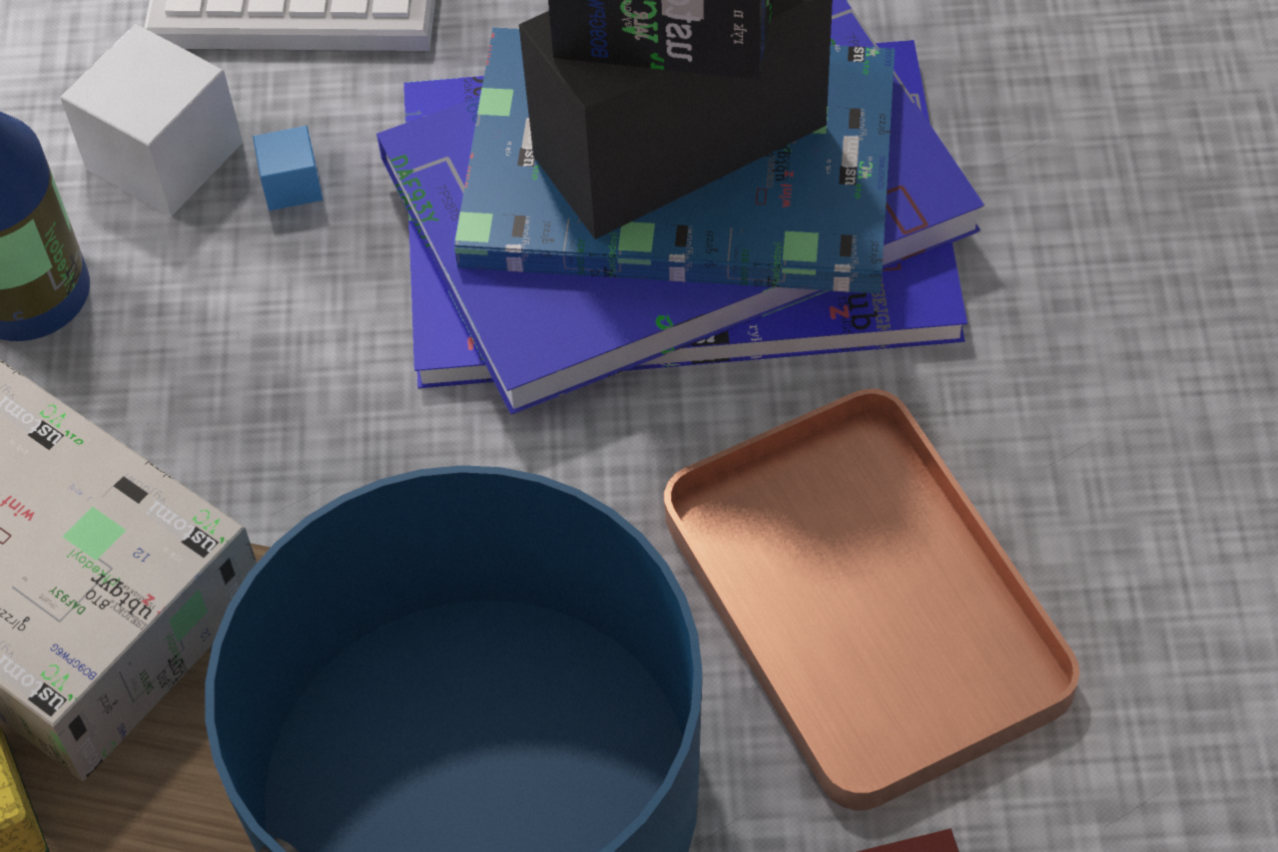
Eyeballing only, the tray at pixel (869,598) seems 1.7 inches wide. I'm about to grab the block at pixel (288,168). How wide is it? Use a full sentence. For the block at pixel (288,168), the width is 0.9 inches.
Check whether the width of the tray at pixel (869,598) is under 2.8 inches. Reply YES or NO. NO
